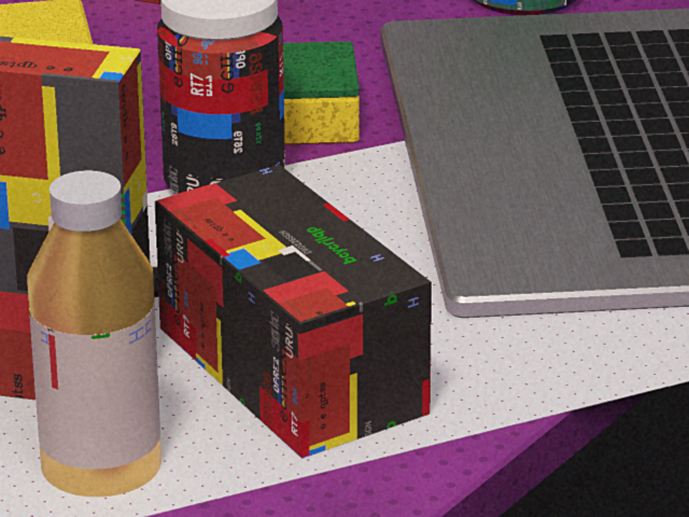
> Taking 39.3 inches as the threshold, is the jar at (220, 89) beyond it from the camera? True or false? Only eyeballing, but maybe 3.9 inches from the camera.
True
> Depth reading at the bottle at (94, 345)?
Around 45.2 inches.
